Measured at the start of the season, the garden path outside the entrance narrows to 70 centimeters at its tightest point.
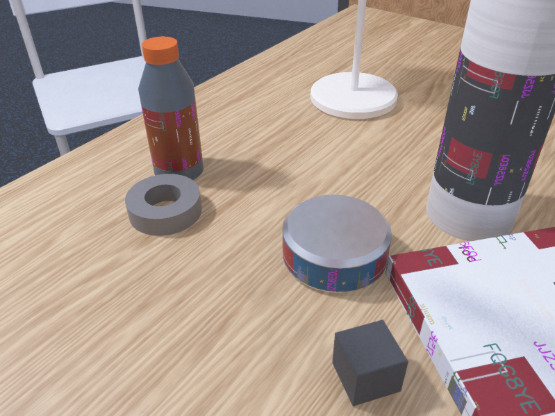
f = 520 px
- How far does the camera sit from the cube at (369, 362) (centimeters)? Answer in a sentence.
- I'd estimate 31.1 centimetres.
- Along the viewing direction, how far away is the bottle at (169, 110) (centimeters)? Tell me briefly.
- Close to 45.9 centimetres.
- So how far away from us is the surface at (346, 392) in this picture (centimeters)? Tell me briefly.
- About 33 centimetres from the camera.
